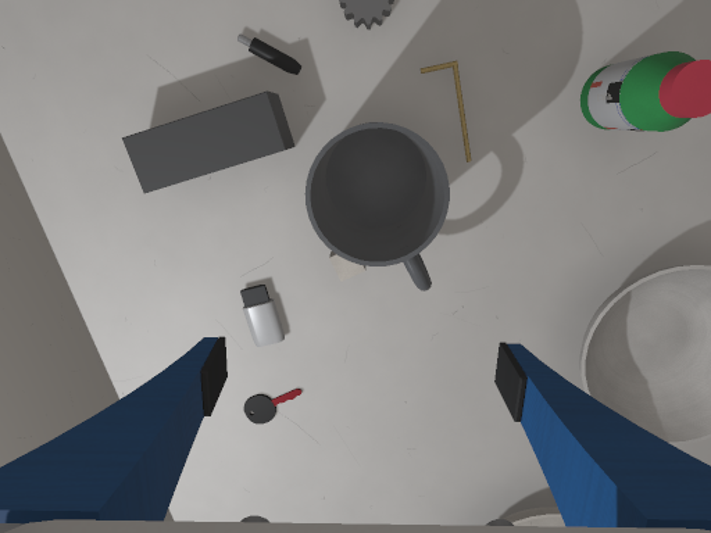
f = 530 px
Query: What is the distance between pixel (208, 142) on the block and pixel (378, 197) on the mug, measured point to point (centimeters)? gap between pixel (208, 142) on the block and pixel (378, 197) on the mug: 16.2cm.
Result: 16.2 cm
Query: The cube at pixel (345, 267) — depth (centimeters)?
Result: around 50.1 cm
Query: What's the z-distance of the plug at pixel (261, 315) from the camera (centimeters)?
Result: around 52.8 cm
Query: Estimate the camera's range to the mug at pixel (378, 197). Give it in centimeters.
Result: around 50.4 cm
